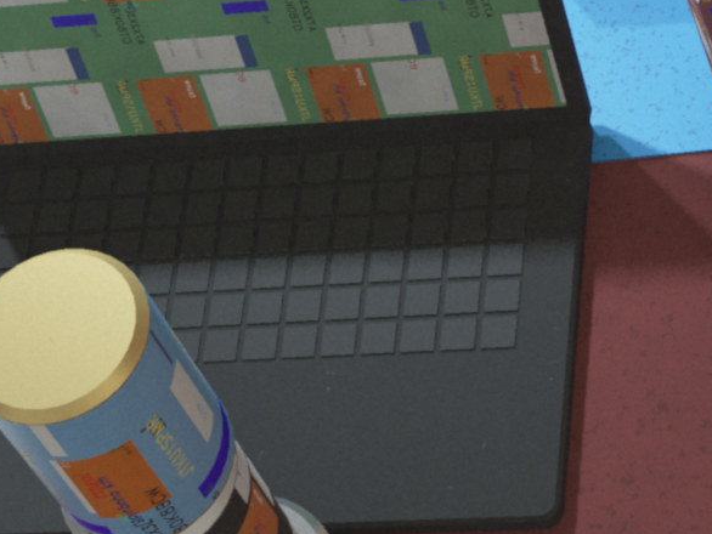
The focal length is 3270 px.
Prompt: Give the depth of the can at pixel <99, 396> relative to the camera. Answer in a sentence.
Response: Seen from the camera, the can at pixel <99, 396> lies at a depth of 1190 millimetres.

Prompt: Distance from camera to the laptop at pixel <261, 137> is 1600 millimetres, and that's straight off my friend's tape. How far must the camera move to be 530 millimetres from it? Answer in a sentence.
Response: That would be 1070 millimetres.

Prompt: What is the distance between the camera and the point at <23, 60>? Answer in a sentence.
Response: The camera sees the point at <23, 60> at a depth of 1588 millimetres.

